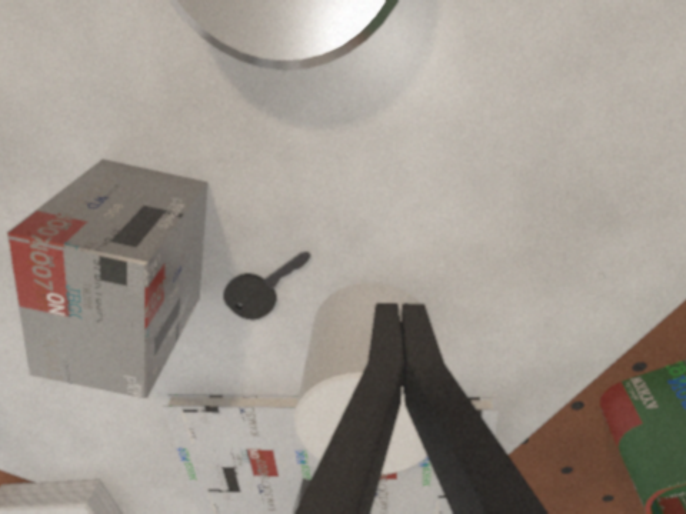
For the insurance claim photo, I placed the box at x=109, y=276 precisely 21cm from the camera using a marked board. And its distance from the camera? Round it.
21cm from the camera.
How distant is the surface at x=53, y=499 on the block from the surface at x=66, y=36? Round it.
Straight line: 35cm.
